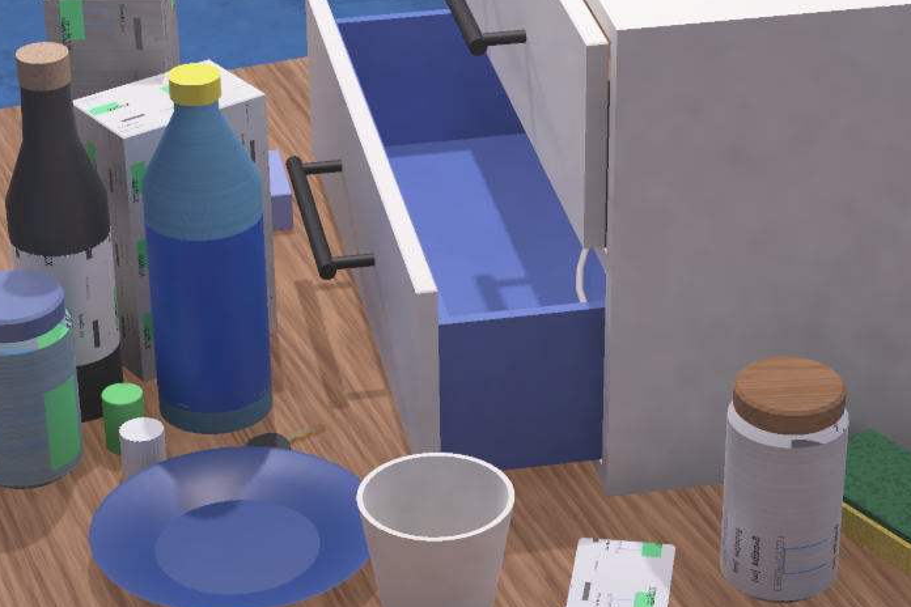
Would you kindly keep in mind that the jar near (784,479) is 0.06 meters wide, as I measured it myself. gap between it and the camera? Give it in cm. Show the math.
Actual size = 6.0 cm (your figure)
Edge pixels: (724, 477), (843, 482)
Apparent size = √((843 − 724)² + (482 − 477)²) = 119 px
Focal length ≈ 2620 px
Depth = focal length × actual size / apparent size = 2620 × 6.0 / 119 = 132.1 cm
